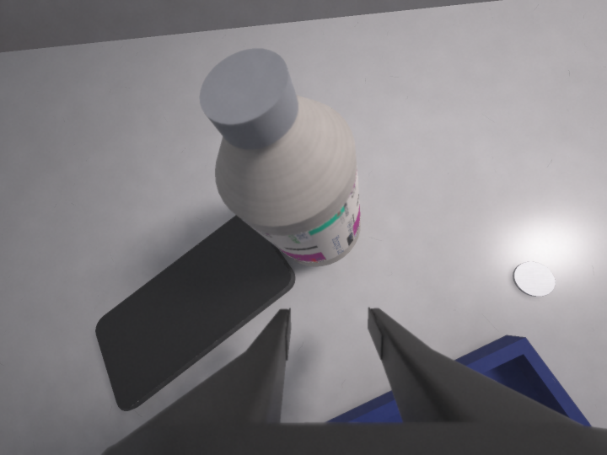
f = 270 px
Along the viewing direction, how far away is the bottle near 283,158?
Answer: 9.6 cm
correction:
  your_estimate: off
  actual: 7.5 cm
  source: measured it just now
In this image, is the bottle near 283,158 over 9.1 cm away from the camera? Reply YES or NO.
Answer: NO
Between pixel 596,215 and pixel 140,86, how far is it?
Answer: 33.7 cm
